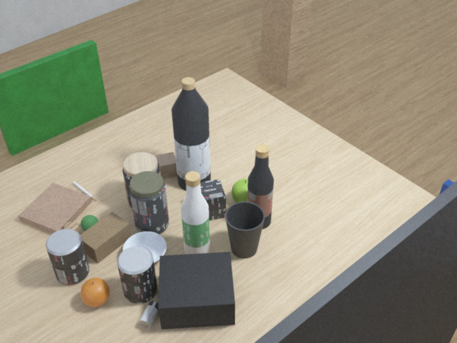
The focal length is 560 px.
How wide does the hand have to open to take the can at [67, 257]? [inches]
about 2.8 inches
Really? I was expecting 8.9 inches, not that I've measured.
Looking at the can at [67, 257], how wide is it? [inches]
about 2.8 inches
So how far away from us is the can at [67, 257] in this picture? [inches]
about 45.7 inches
